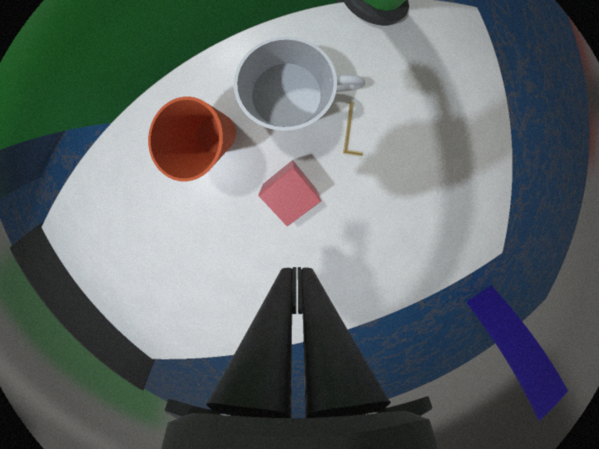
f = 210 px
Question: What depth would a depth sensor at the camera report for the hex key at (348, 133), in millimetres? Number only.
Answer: 238

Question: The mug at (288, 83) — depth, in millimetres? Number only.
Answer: 209

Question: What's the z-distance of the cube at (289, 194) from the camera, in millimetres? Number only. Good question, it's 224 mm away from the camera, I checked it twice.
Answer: 224

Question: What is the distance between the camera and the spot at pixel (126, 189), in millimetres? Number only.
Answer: 253

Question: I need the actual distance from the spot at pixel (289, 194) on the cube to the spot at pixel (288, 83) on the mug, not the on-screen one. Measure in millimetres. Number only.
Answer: 133

